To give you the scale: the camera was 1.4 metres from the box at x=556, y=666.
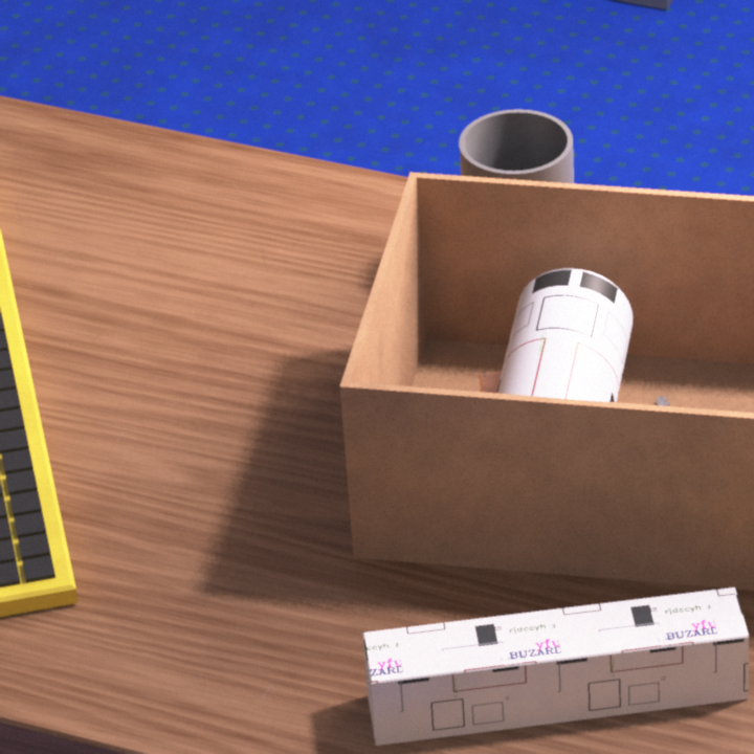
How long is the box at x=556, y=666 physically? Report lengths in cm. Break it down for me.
Depth = 140.0 cm, as given
Edge pixels: (368, 689), (748, 641)
Size in pixels = √((748 - 368)² + (689 - 641)²) = 383 px
Focal length ≈ 3620 px
True size = depth · size in pixels / focal length = 140.0 · 383 / 3620 = 14.8 cm
